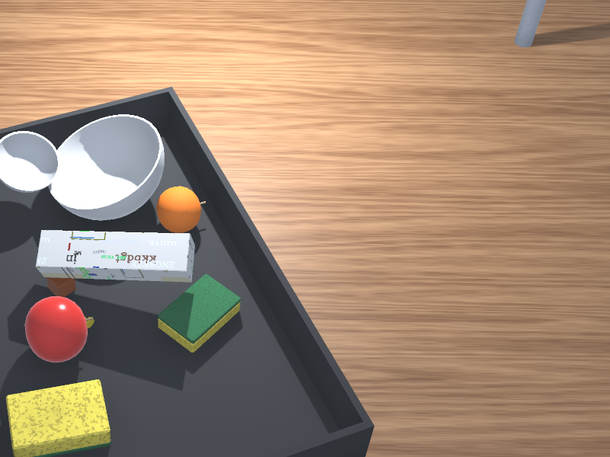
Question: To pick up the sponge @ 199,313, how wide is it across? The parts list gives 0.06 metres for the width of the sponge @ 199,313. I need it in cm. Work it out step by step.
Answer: True span ≈ 6.0 cm (as stated)
There's nothing to calculate: the width is 6.0 cm.
